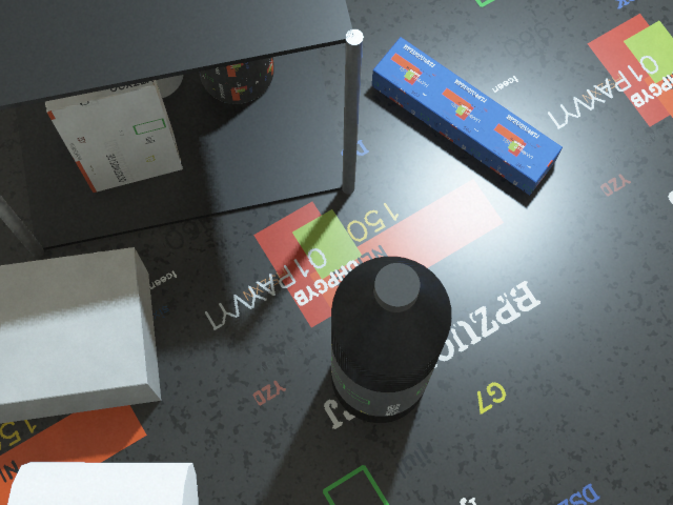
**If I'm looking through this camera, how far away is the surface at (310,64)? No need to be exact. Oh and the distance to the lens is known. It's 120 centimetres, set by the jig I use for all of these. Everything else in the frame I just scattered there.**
120 centimetres

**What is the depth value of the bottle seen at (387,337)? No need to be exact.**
83 centimetres

